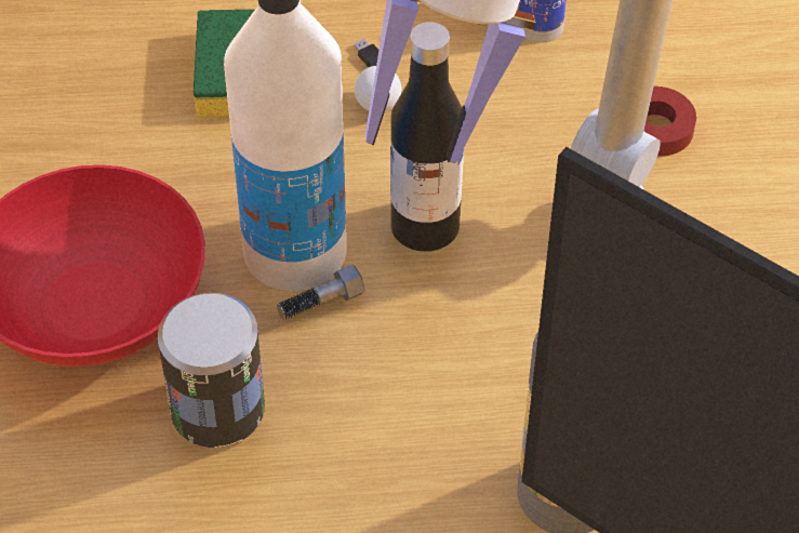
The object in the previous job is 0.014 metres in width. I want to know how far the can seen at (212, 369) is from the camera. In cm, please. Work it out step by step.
True size: about 7.1 cm
Opposite edges: (165, 377), (260, 363)
Apparent size = sqrt((260 - 165)^2 + (377 - 363)^2) = 96 px
Focal length: about 1730 px
Distance from the camera = focal length * true size / apparent size = 1730 * 7.1 / 96 = 127.9 cm
